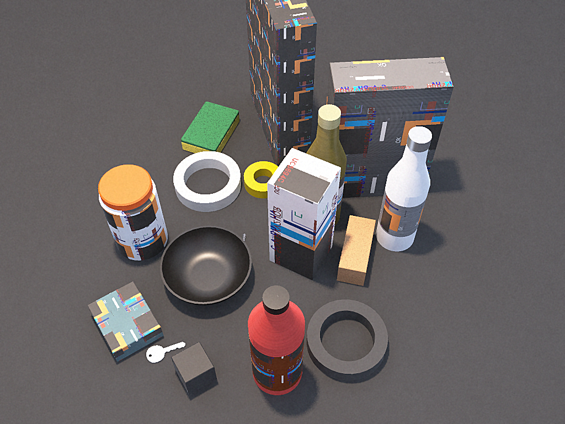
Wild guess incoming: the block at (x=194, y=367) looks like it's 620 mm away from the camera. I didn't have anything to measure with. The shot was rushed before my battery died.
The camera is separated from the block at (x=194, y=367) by 840 mm.
